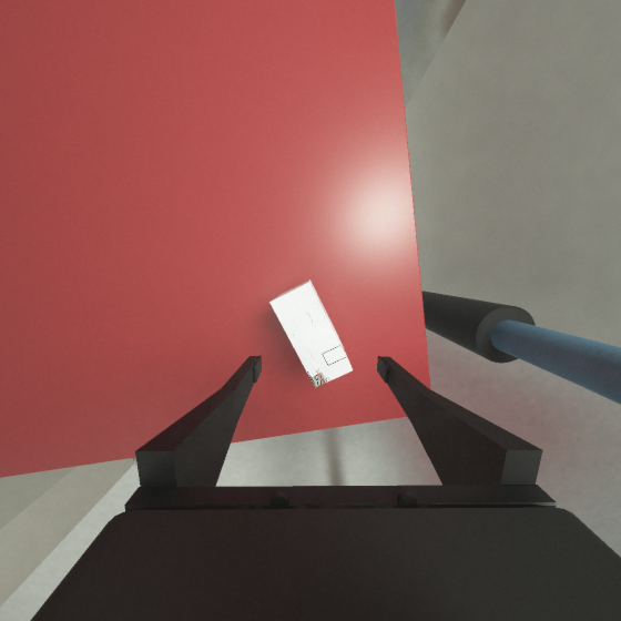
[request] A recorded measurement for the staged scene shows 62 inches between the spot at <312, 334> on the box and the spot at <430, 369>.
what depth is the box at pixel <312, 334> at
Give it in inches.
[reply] 11.9
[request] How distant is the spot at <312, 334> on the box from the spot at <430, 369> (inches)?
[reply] 62
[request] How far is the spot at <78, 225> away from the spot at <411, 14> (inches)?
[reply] 77
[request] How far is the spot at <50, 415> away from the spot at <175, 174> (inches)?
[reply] 21.1
